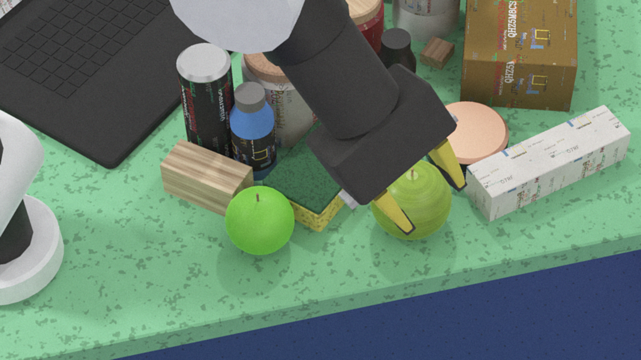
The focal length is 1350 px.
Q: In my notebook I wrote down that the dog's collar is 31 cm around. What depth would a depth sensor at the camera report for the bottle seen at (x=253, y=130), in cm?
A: 132.1
